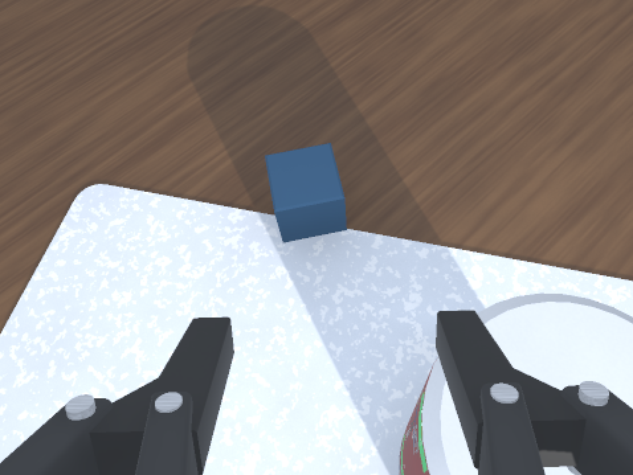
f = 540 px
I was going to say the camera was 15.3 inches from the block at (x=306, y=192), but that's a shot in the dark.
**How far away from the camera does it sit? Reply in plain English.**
Somewhere near 10.1 inches.

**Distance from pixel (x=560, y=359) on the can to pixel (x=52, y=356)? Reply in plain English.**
Straight line: 9 inches.

